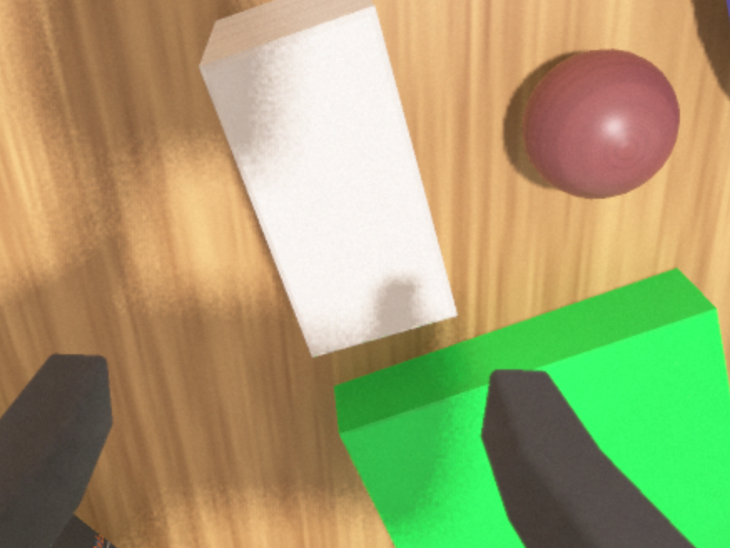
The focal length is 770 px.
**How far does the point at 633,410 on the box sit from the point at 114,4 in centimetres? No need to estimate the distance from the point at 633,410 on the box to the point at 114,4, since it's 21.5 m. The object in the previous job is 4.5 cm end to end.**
Roughly 21.5 cm. The 21.5 m figure must have the wrong number or unit.

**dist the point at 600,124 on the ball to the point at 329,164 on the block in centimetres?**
7.6 cm.

